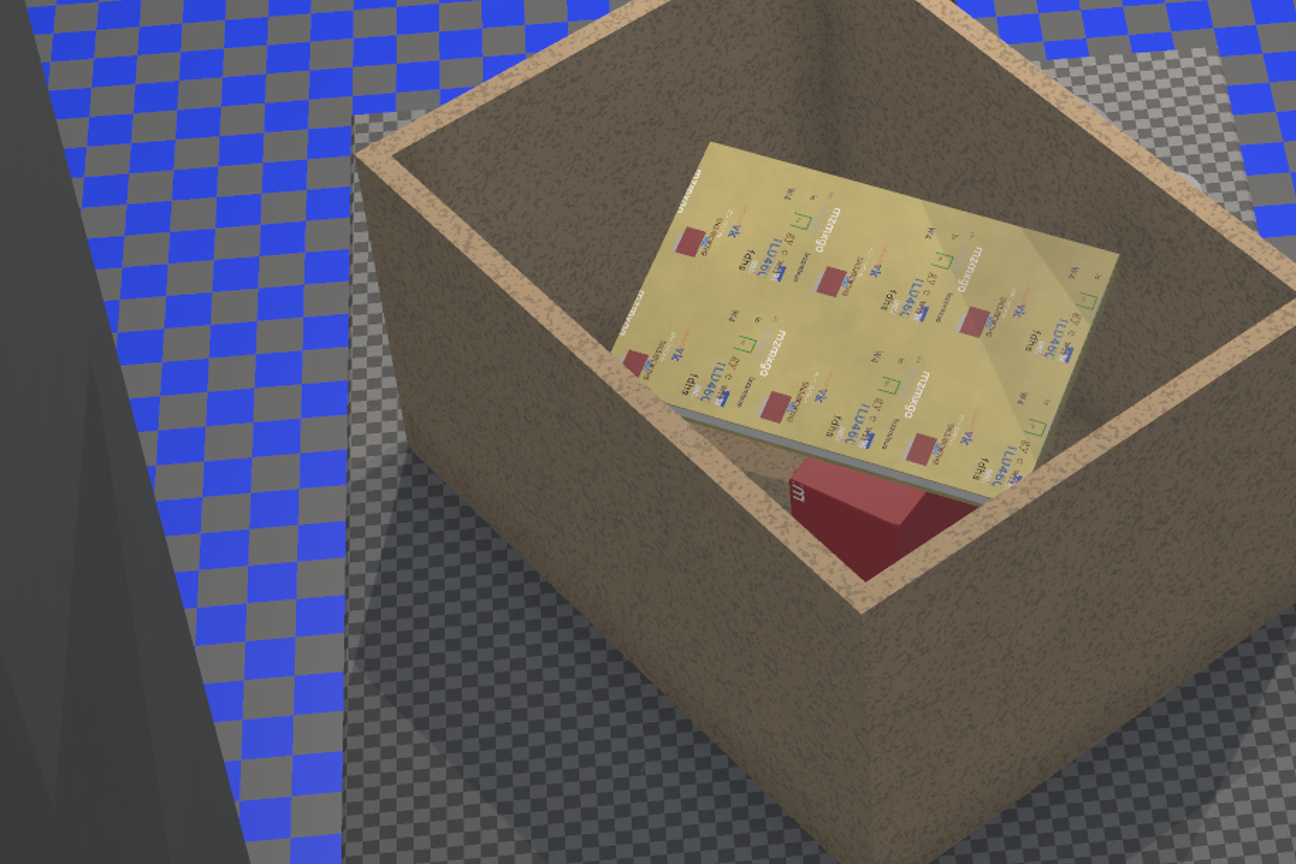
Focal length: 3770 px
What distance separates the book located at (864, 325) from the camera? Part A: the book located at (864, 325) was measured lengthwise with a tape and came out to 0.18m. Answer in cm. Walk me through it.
Actual size ≈ 18.0 cm, as given
Edge pixels: (653, 264), (1071, 387)
Apparent size = √((1071 - 653)² + (387 - 264)²) = 436 px
Depth = focal length · actual size / apparent size = 3770 · 18.0 / 436 = 155.6 cm
